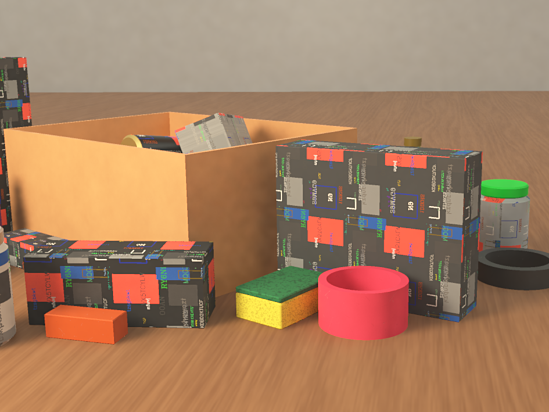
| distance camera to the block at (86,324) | 0.763 metres |
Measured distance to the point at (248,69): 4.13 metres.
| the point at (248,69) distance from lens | 4.13 metres |
